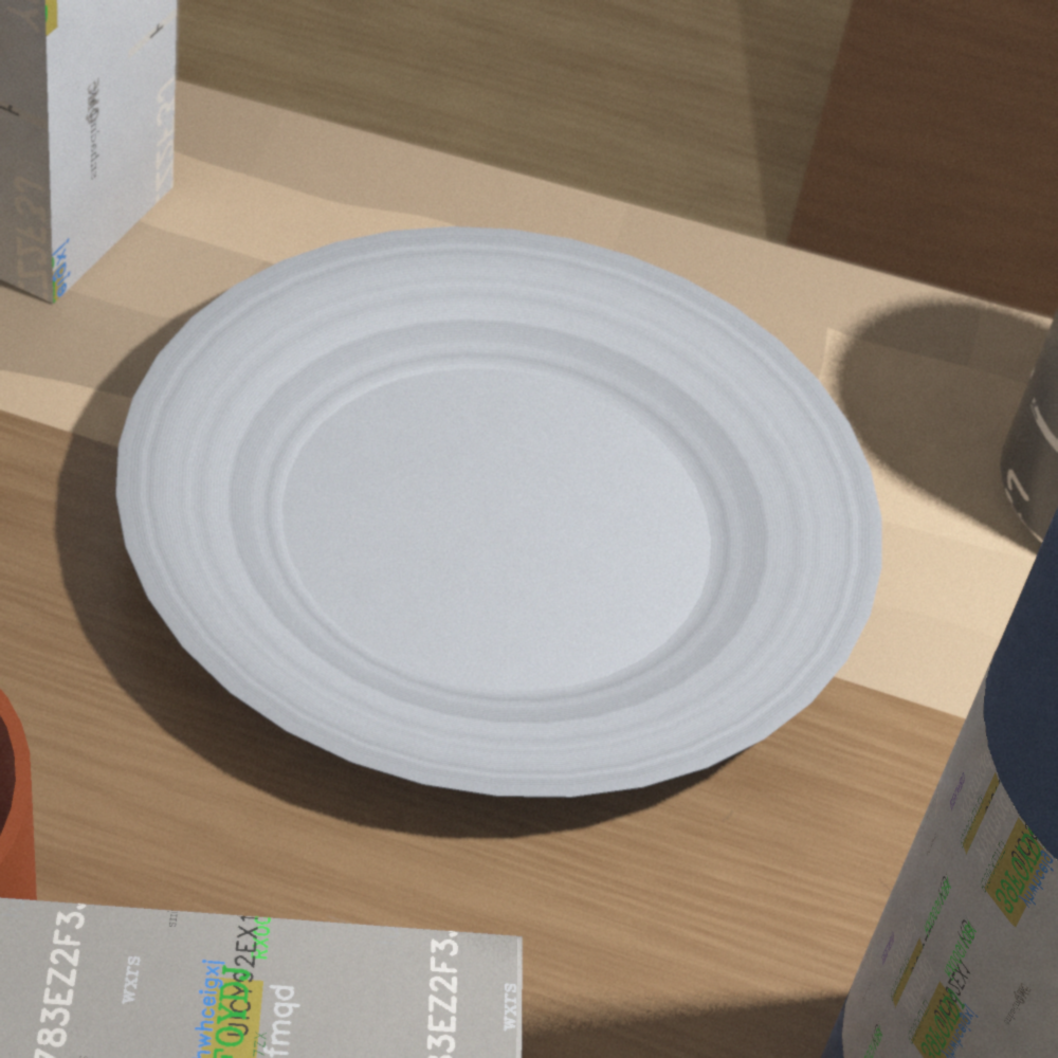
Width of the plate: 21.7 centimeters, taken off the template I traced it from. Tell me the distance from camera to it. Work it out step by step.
True span = 21.7 cm (given)
Opposite edges: (119, 448), (879, 575)
Span in the image = √((879 − 119)² + (575 − 448)²) = 771 px
Focal length ≈ 2400 px
Depth = focal length × true span / span in the image = 2400 × 21.7 / 771 = 67.5 cm
